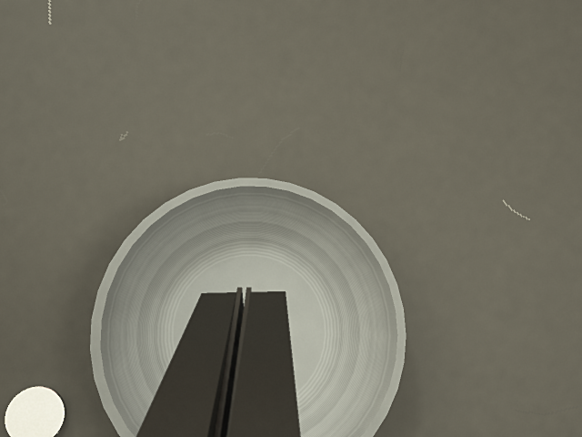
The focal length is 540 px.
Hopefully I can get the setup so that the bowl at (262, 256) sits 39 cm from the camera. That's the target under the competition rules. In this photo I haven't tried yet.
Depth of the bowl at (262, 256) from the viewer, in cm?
19.9 cm
